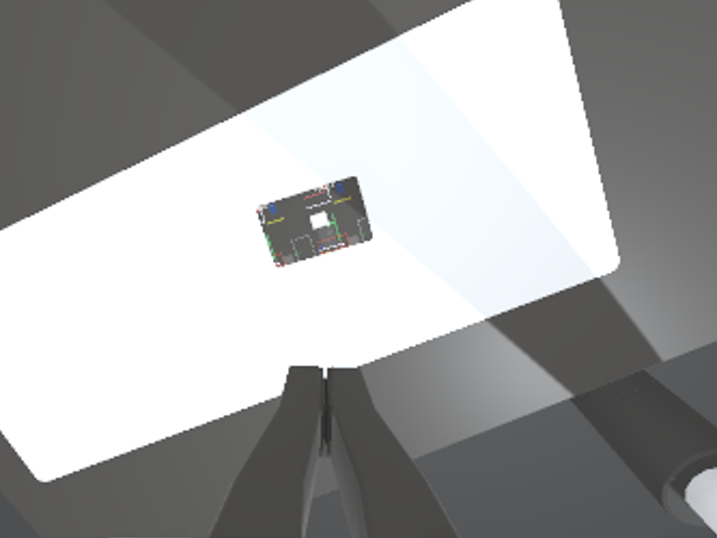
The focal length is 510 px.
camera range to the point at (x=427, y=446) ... 0.486 m.
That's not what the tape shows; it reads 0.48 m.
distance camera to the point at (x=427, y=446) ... 0.48 m.
